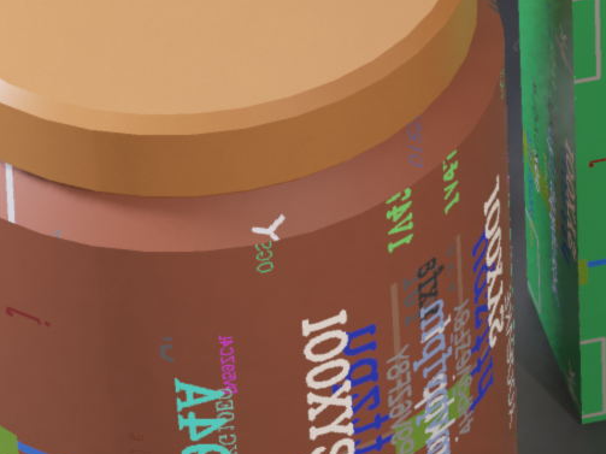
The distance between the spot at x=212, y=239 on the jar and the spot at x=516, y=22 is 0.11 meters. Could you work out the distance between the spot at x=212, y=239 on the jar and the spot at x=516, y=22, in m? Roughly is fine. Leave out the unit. 0.11
